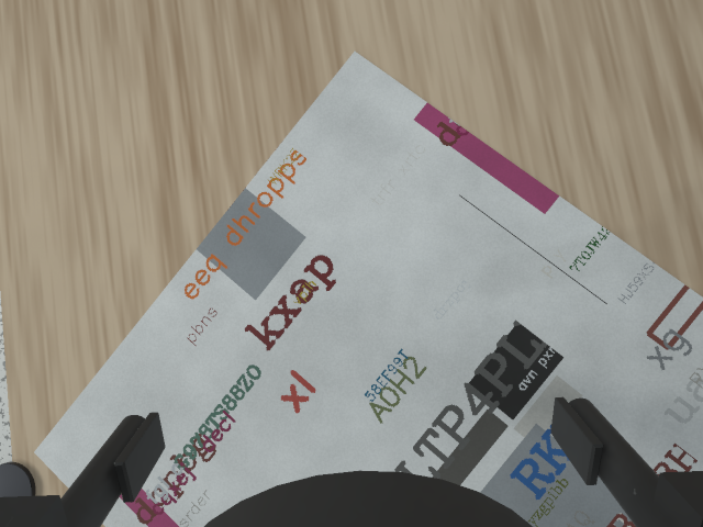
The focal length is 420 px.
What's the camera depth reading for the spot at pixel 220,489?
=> The depth is 16.1cm.
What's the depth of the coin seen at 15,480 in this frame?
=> About 16.9cm from the camera.
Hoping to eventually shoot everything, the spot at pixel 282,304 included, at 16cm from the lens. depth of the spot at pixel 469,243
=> Depth: 15.7cm.
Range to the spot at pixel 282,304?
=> 16.4cm or so.
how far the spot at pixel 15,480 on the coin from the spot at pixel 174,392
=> I get 7.5cm.
